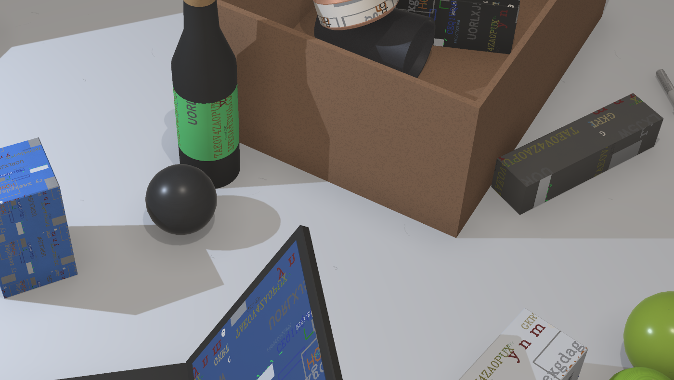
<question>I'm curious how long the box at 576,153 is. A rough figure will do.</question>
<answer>0.19 m.</answer>
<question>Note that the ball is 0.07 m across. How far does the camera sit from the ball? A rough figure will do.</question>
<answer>1.1 m.</answer>
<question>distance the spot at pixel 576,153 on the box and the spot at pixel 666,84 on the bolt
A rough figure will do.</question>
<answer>0.21 m.</answer>
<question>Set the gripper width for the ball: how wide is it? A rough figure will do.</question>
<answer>0.07 m.</answer>
